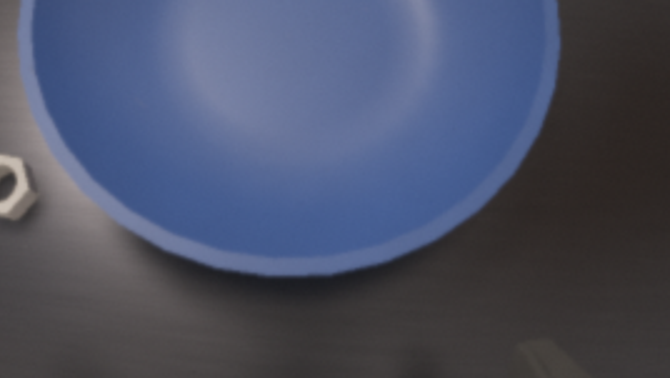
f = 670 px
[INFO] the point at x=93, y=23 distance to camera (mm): 139
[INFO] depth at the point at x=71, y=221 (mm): 139
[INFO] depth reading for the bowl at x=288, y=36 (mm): 149
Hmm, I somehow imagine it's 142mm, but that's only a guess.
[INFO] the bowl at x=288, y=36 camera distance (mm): 149
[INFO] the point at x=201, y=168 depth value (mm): 137
